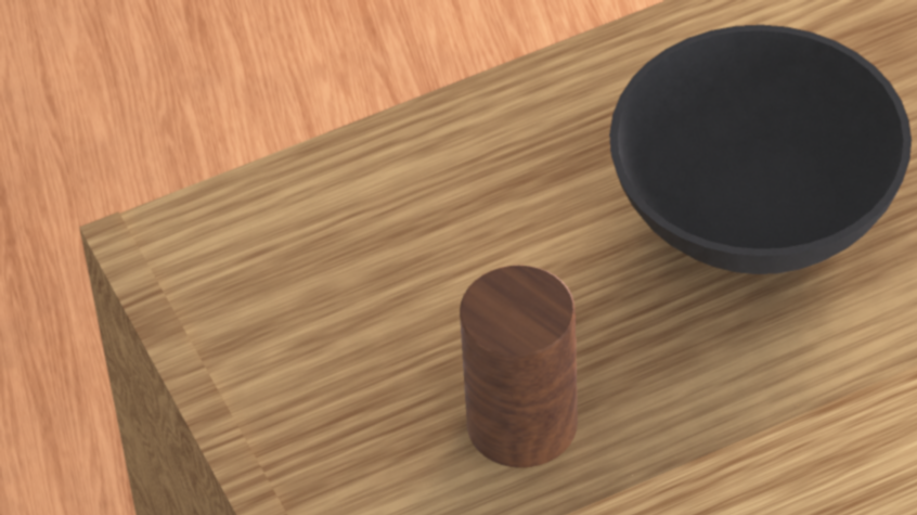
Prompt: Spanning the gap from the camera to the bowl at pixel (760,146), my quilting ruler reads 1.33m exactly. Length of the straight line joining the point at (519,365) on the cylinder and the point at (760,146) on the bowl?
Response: About 0.17m

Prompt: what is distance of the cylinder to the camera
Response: About 1.21m

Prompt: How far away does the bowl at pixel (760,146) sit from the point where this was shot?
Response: 1.33m

